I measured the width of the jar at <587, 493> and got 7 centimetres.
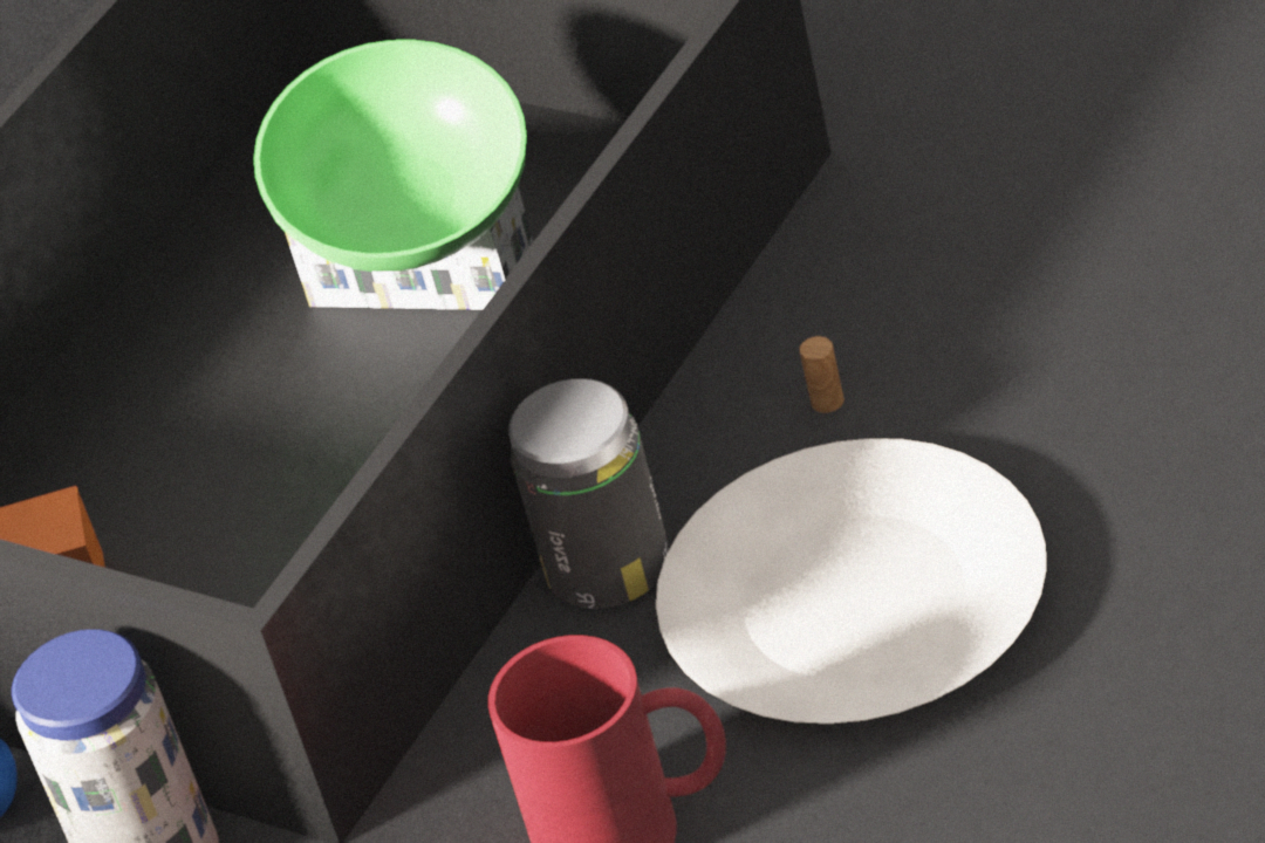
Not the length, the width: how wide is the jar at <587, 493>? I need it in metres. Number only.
0.07

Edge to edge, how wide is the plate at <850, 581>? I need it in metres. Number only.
0.21

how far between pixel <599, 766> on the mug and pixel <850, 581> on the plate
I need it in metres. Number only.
0.25

